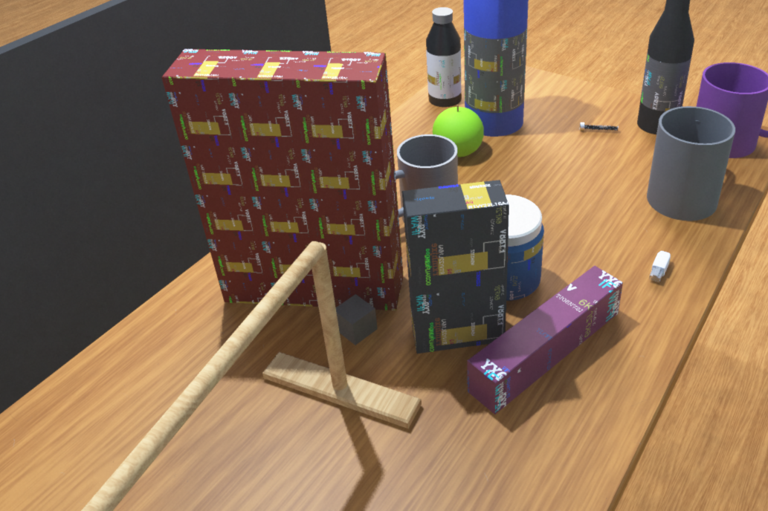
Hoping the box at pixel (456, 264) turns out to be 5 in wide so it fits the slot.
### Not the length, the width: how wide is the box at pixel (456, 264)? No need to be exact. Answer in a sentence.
Measured across, the box at pixel (456, 264) comes to 4 in.

